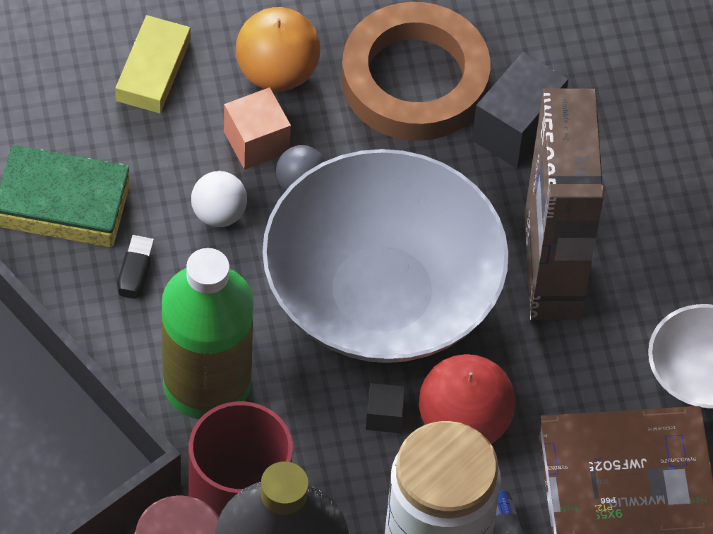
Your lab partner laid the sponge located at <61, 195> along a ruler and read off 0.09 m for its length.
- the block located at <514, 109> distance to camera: 2.54 m
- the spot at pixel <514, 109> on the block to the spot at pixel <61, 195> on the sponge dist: 0.33 m
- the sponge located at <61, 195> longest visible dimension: 0.09 m
